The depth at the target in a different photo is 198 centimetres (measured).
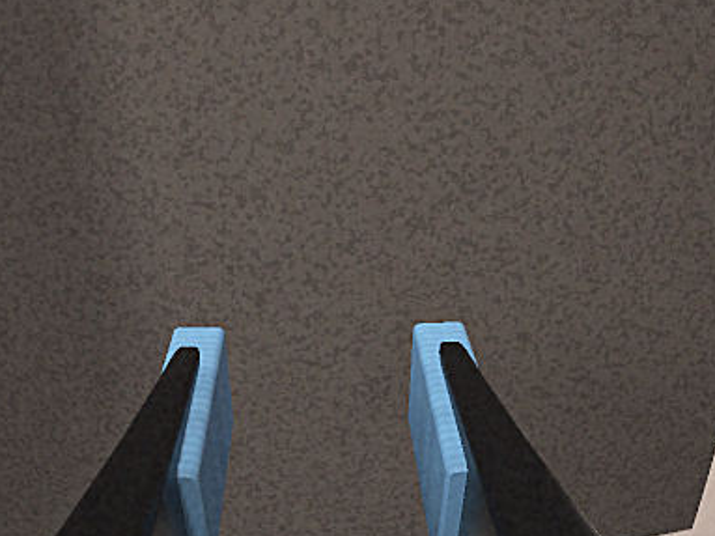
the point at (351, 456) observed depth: 18 centimetres
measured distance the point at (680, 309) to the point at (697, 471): 6 centimetres
